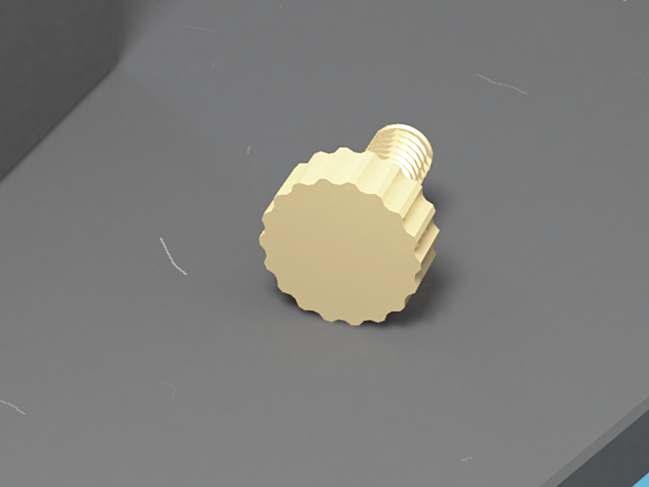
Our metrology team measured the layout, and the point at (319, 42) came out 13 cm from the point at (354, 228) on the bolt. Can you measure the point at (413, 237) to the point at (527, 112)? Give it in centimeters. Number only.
10
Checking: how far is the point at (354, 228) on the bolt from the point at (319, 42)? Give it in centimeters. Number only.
13
